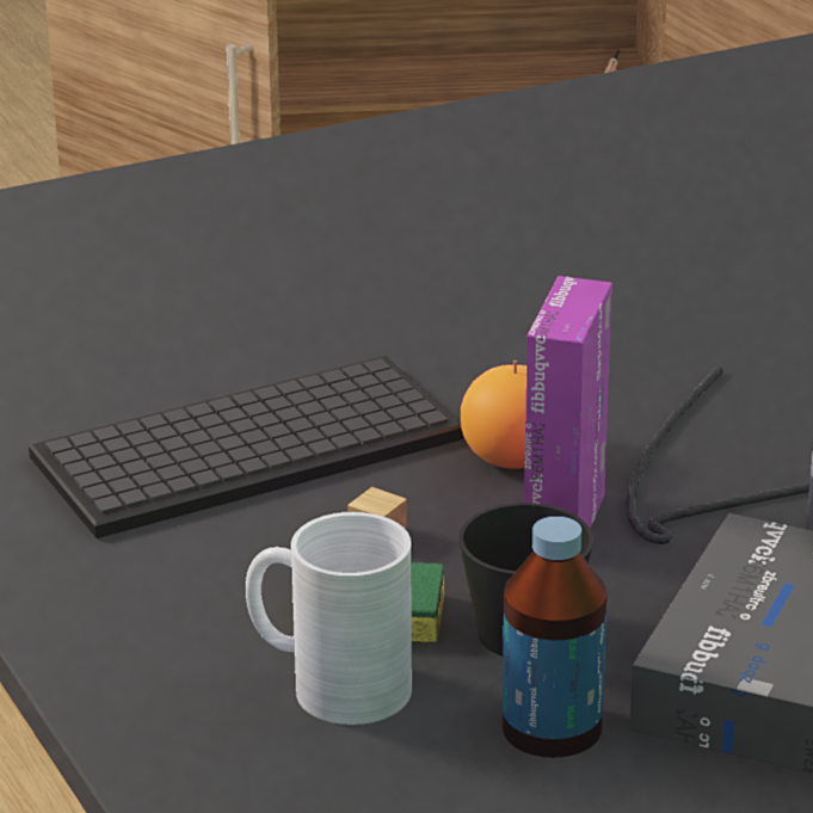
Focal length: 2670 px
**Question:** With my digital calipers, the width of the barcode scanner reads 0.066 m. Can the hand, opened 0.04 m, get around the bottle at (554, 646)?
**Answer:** nope

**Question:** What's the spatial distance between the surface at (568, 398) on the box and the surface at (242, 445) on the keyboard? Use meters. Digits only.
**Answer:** 0.3

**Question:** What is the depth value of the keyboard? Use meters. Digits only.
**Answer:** 2

